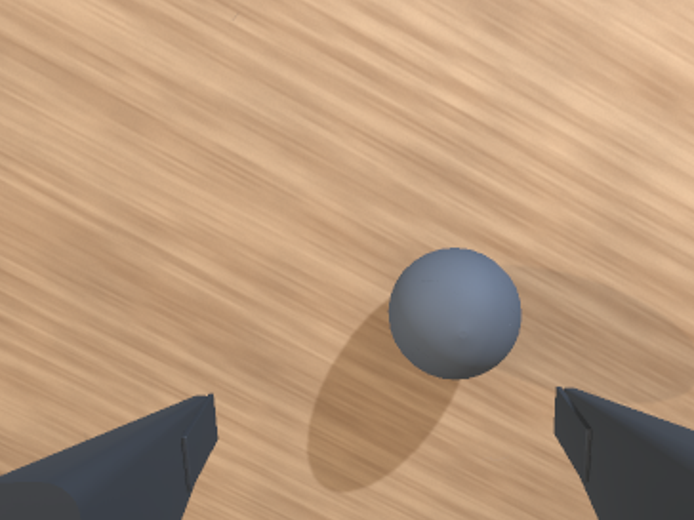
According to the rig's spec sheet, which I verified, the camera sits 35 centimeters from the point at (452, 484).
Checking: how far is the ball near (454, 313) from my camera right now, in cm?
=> roughly 26 centimeters
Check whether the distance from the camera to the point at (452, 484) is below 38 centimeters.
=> yes
